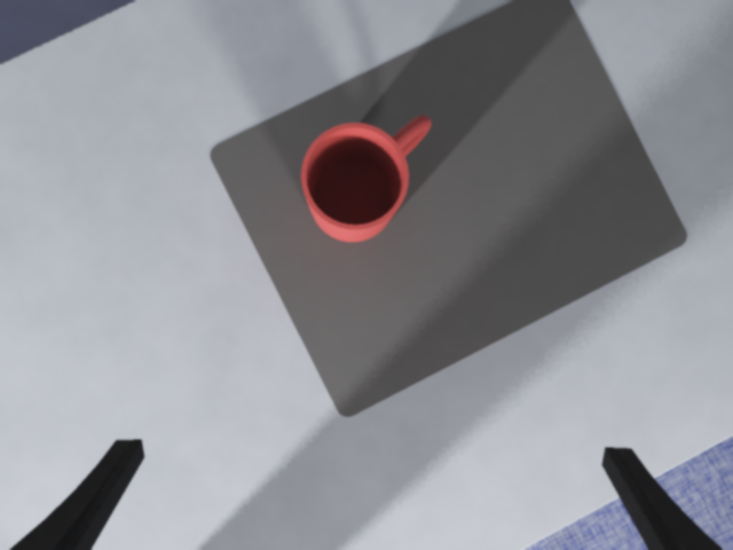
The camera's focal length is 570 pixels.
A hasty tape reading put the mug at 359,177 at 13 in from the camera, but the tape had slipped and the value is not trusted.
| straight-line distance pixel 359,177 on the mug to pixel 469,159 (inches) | 3 |
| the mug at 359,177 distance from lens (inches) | 17 |
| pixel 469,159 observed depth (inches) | 18 |
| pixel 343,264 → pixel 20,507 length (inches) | 12 |
